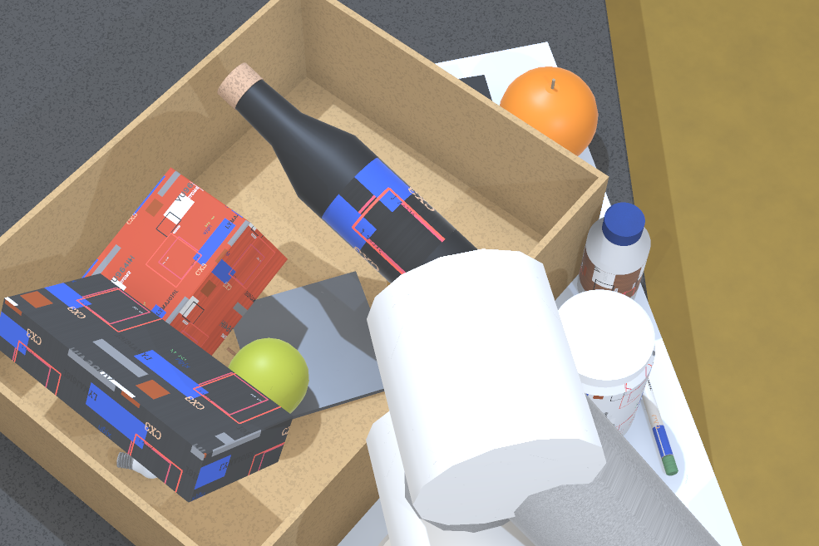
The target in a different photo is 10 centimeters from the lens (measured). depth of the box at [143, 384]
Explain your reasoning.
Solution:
Real span ~ 19.8 cm
Edges: (18, 294), (256, 471)
Apparent span = sqrt((256 - 18)**2 + (471 - 294)**2) = 297 px
Focal length ~ 1440 px
Distance from the camera = focal length * real span / apparent span = 1440 * 19.8 / 297 = 96.0 cm
